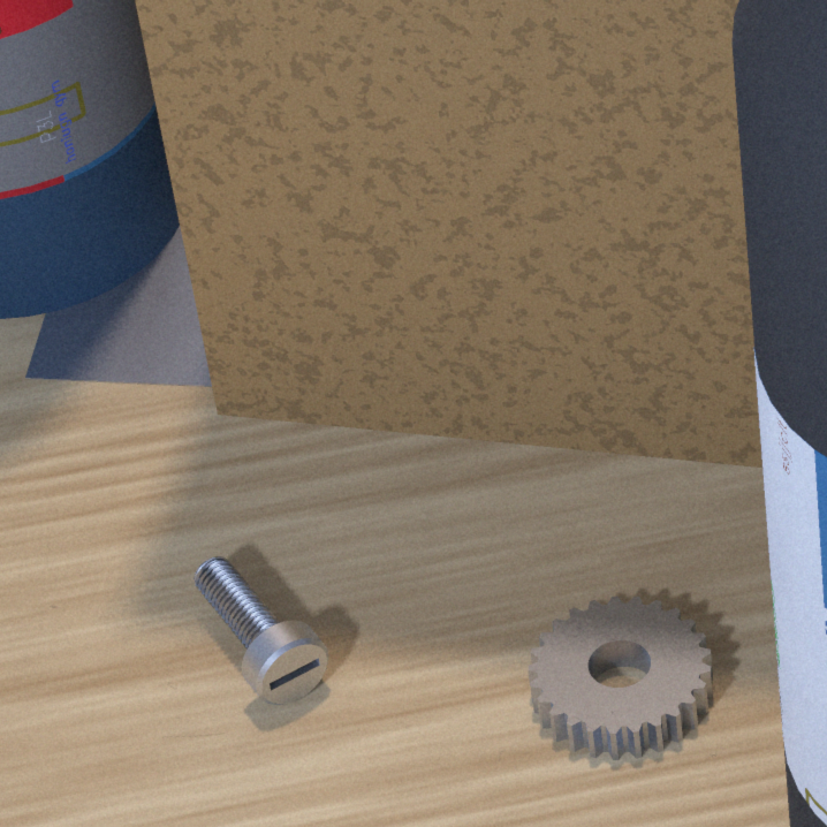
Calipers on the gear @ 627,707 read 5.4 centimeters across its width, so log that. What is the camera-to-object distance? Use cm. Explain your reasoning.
Actual size ~ 5.4 cm (as stated)
Endpoints: (530, 686), (711, 669)
Size in the image = sqrt((711 - 530)**2 + (686 - 669)**2) = 182 px
Focal length ~ 4440 px
Distance = focal length * actual size / size in the image = 4440 * 5.4 / 182 = 131.7 cm
